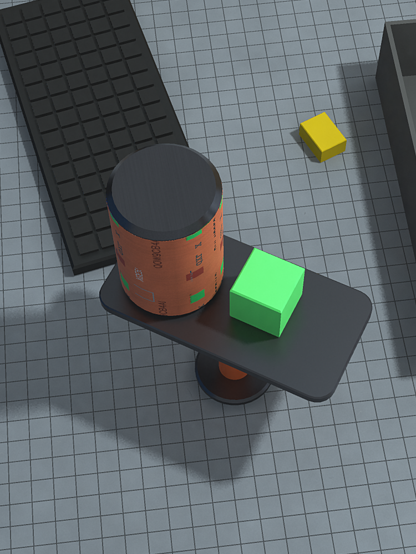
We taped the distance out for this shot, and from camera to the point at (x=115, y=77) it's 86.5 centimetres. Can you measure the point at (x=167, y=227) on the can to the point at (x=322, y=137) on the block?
28 centimetres.
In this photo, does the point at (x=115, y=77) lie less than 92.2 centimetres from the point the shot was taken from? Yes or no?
Yes.
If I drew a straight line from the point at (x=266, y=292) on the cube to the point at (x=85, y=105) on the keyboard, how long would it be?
28.7 centimetres.
